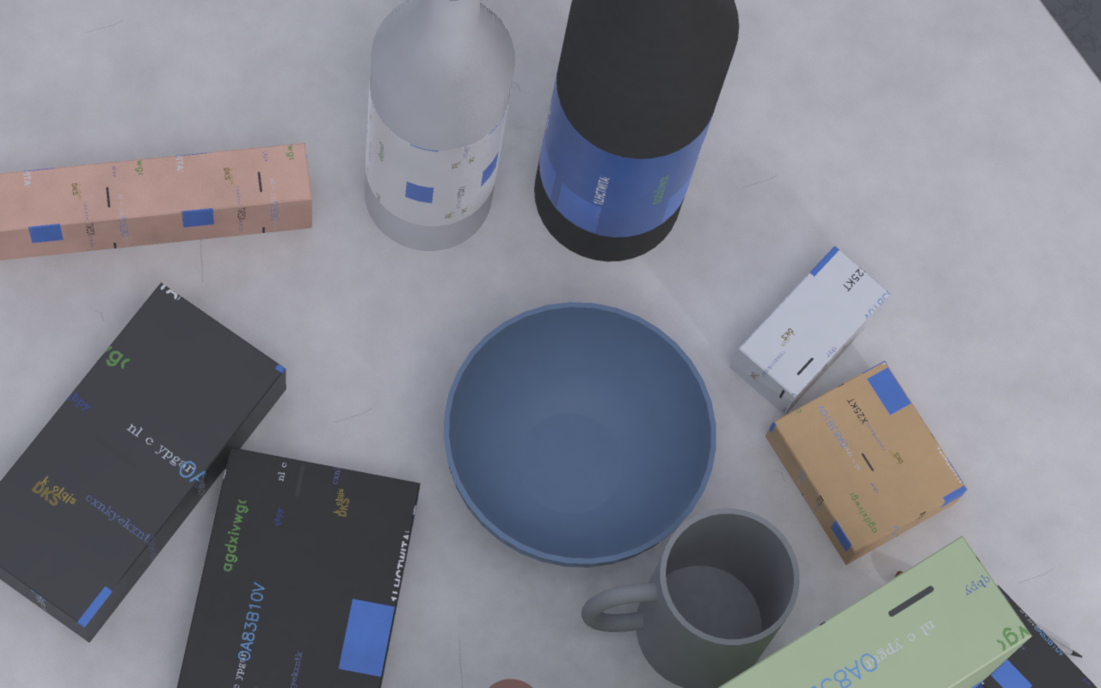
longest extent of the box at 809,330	0.09 meters
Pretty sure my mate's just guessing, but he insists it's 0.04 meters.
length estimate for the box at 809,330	0.09 meters
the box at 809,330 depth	1.58 meters
